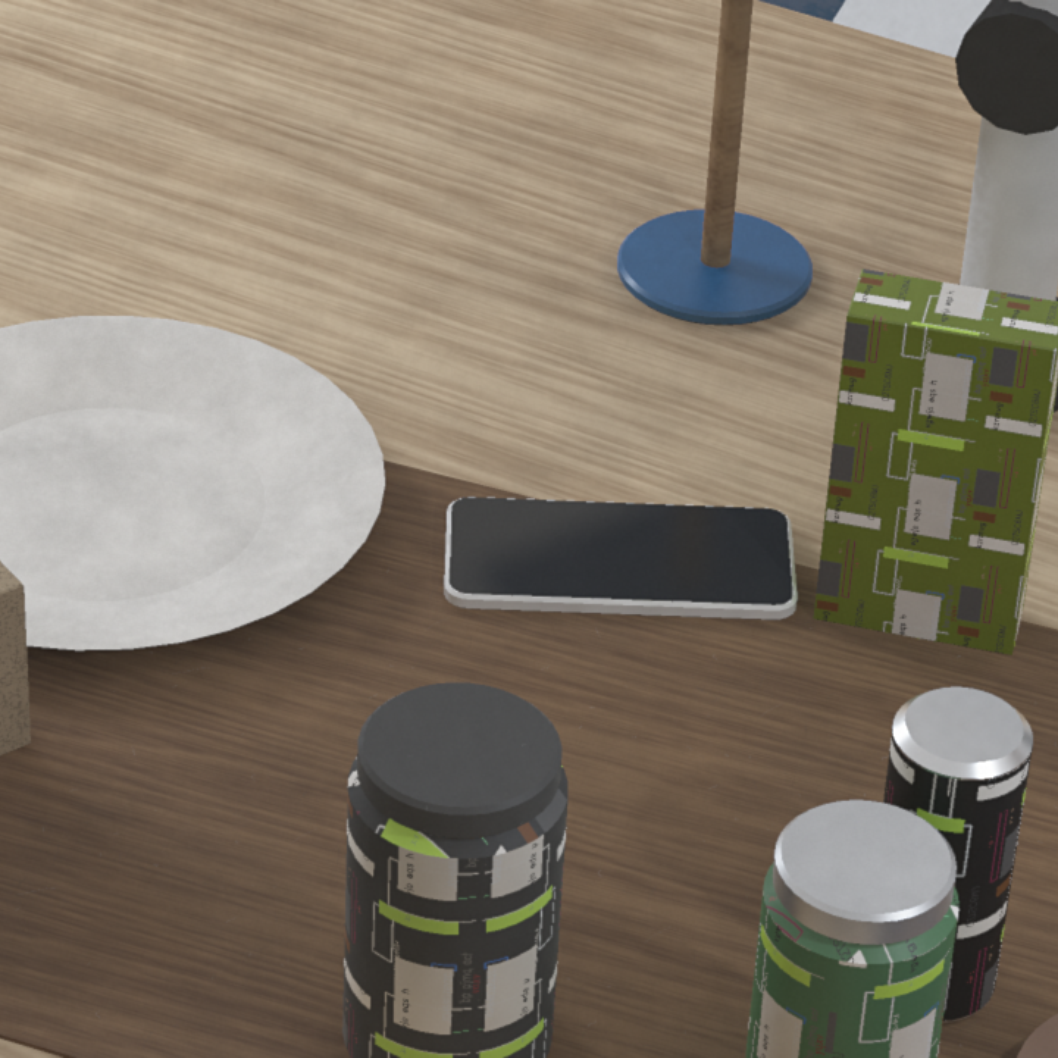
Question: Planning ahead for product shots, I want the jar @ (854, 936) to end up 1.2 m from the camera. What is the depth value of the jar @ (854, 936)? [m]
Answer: 1.43 m

